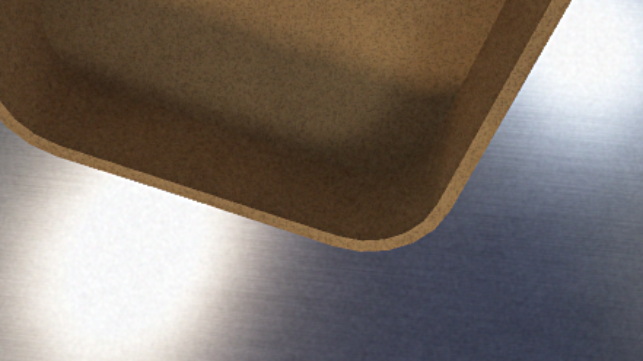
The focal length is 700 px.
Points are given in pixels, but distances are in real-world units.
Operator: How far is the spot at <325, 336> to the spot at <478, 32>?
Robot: 0.186 metres
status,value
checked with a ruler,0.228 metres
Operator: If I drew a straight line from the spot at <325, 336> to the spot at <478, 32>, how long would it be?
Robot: 0.228 metres
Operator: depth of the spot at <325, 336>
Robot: 0.459 metres
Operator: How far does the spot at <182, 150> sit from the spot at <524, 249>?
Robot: 0.199 metres
